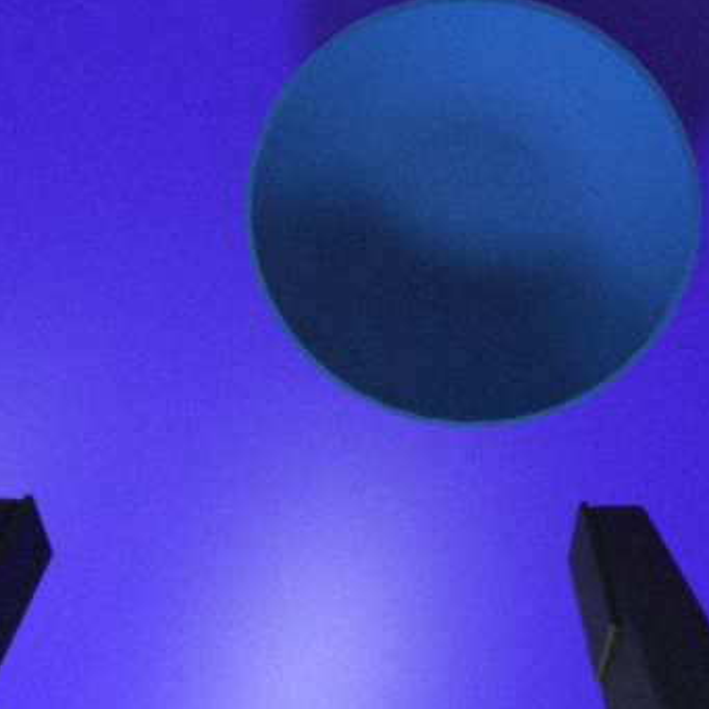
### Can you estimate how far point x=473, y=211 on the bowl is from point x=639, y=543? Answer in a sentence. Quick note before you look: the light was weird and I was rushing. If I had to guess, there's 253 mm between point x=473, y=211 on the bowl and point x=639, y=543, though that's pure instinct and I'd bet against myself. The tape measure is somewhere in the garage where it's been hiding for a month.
The segment joining point x=473, y=211 on the bowl and point x=639, y=543 has a length of 246 mm.

